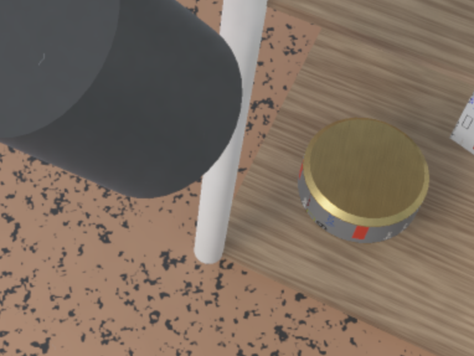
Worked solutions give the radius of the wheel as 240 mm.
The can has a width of 82 mm.
